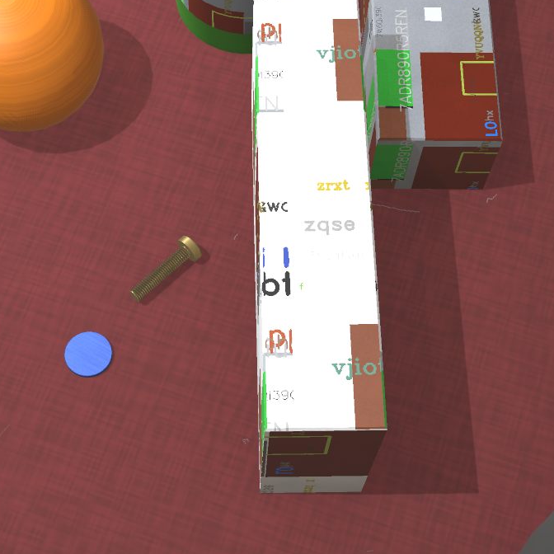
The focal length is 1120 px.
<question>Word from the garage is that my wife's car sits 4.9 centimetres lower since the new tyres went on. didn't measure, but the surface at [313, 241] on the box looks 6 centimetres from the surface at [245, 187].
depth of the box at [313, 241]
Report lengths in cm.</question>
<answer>39 centimetres</answer>
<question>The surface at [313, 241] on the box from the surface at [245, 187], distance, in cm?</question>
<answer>11 centimetres</answer>
